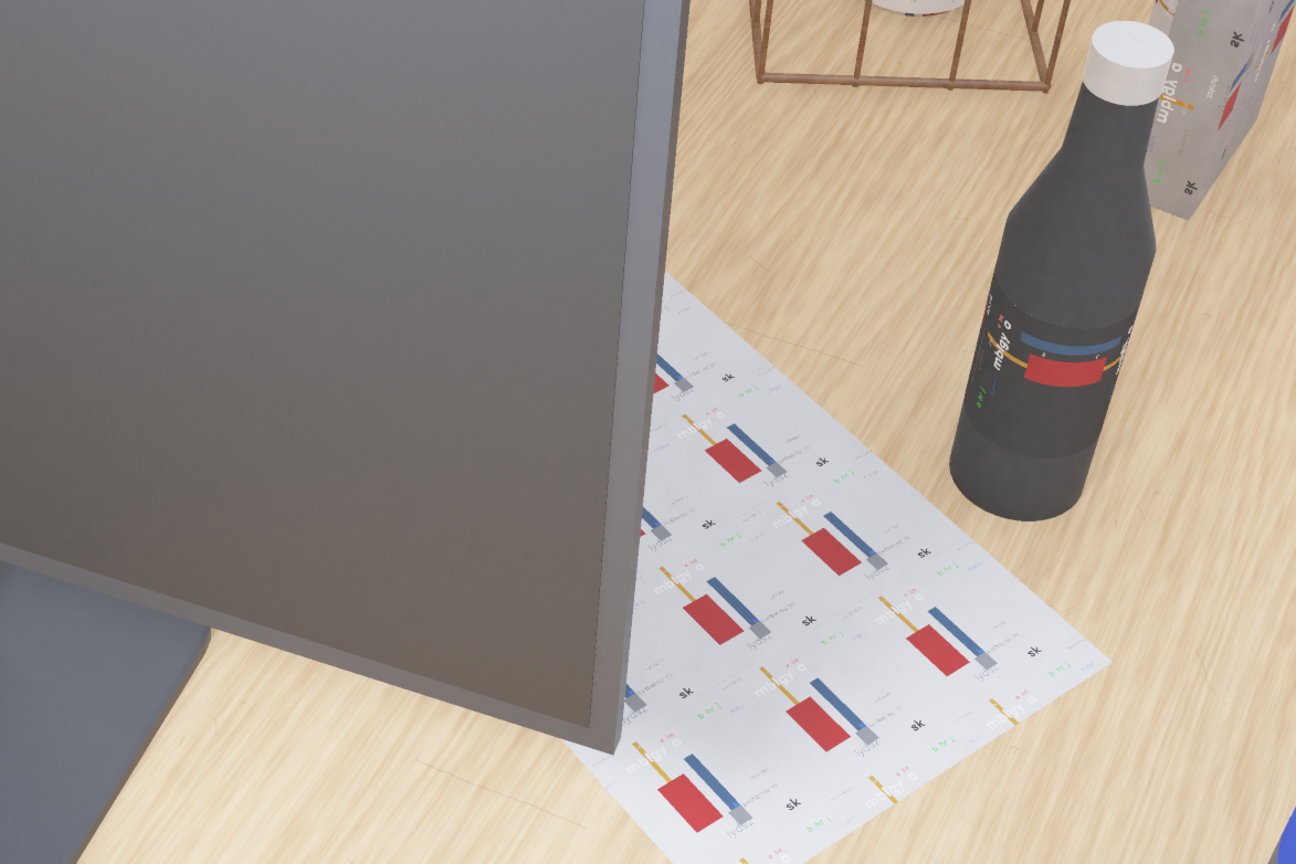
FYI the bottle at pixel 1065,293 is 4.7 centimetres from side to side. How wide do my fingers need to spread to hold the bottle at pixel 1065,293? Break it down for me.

Real size ≈ 4.7 cm (your figure)
There's nothing to calculate: the width is 4.7 cm.
